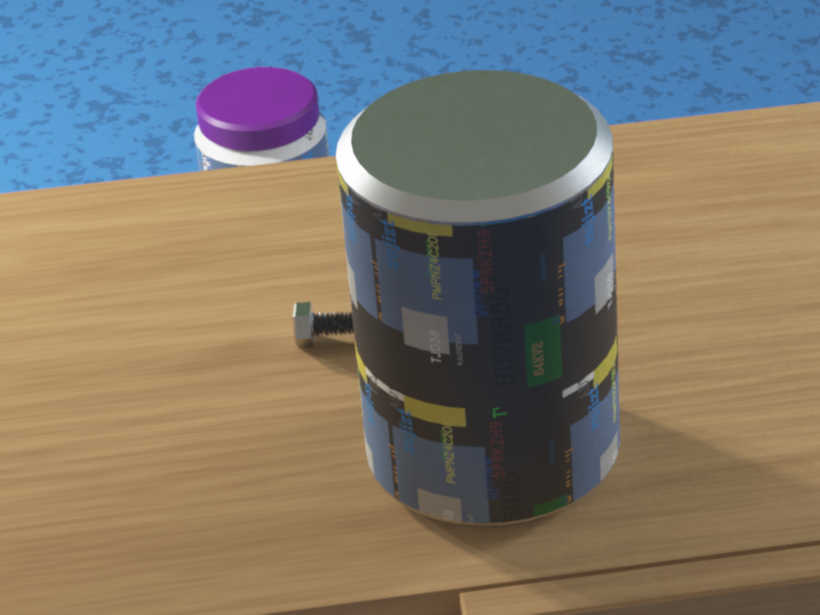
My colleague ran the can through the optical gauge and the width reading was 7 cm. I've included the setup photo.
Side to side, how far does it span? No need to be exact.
7 cm
